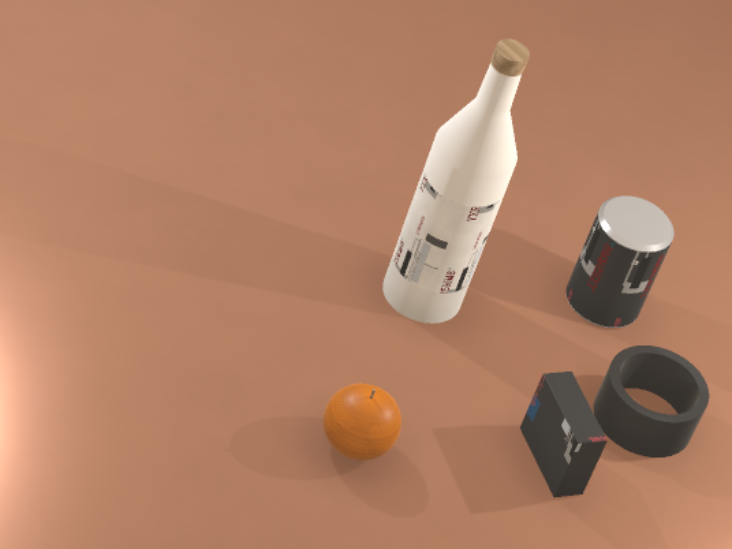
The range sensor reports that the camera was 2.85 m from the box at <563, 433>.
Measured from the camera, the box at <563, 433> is 2.85 m away.
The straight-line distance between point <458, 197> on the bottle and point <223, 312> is 0.29 m.
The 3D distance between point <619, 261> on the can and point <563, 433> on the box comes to 0.26 m.
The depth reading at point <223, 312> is 2.96 m.
